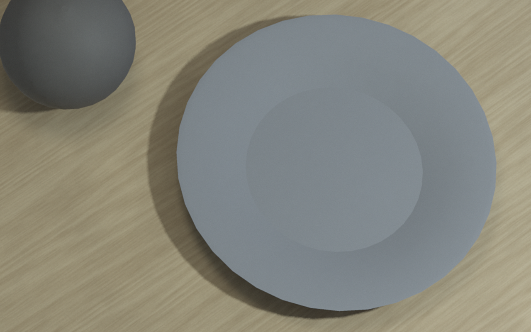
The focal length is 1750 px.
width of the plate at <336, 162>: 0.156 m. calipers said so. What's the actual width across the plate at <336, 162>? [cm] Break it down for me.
Physical size = 15.6 cm (given)
Answer: 15.6 cm
